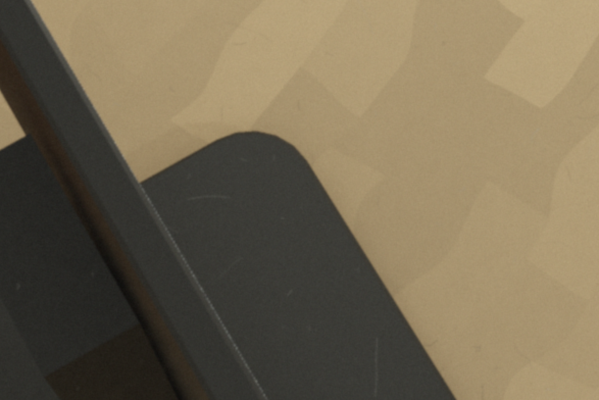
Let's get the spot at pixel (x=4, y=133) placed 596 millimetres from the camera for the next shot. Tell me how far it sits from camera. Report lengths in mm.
782 mm
